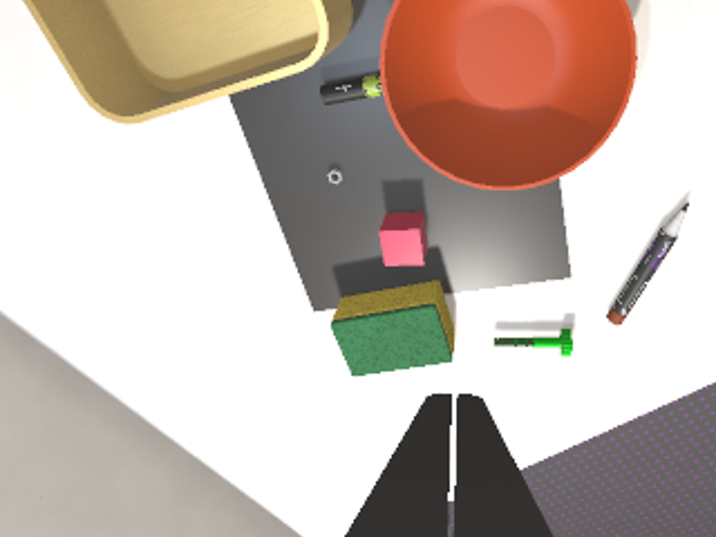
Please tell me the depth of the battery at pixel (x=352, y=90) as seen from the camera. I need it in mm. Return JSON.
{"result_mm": 397}
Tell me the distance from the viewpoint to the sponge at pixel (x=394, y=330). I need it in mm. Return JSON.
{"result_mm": 464}
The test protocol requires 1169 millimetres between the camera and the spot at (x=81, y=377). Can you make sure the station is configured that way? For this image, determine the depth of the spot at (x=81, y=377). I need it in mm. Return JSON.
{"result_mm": 625}
